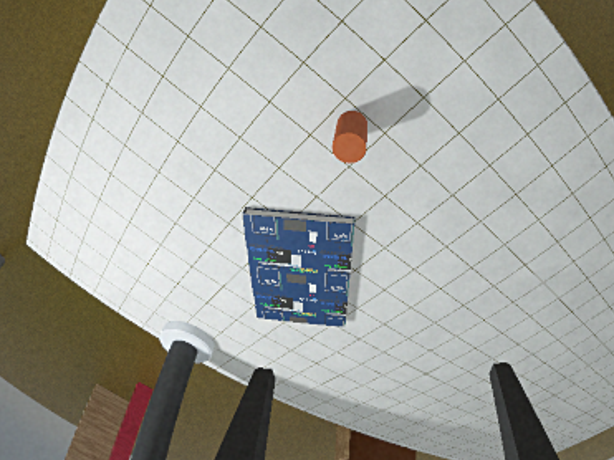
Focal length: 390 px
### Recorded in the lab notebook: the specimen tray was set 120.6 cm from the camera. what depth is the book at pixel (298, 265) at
Approx. 44.8 cm.

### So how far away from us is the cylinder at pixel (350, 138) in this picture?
Approx. 30.2 cm.

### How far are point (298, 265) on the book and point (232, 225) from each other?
Approx. 8.8 cm.

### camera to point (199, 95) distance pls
Approx. 34.9 cm.

